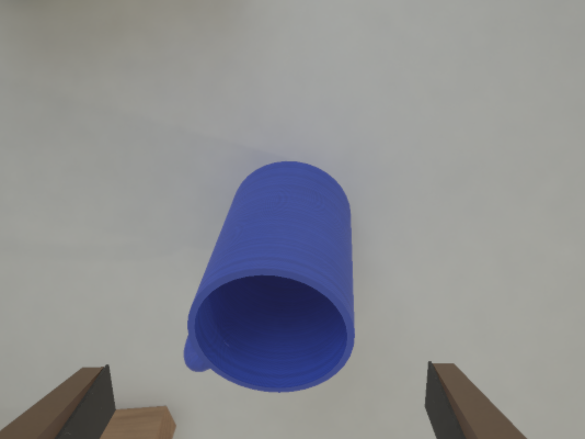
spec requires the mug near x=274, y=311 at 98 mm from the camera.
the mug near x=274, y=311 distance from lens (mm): 256
